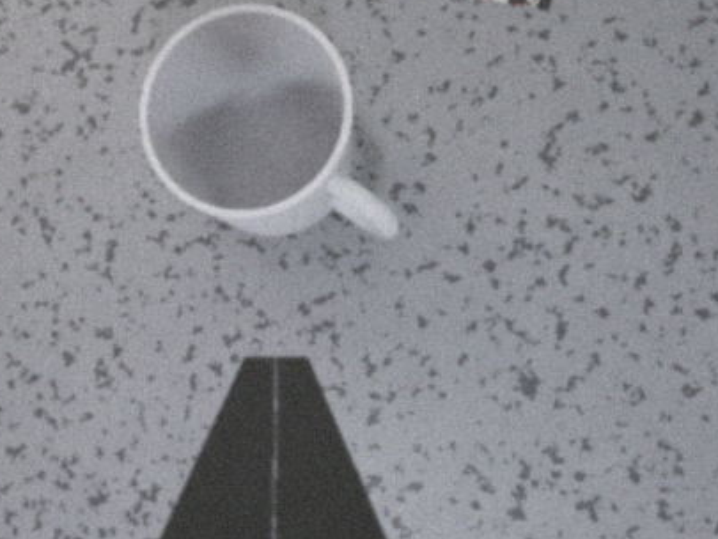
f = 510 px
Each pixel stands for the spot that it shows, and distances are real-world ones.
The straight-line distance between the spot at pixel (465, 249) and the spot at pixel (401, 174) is 0.055 m.
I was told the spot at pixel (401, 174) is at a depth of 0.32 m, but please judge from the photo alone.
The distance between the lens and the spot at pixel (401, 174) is 0.293 m.
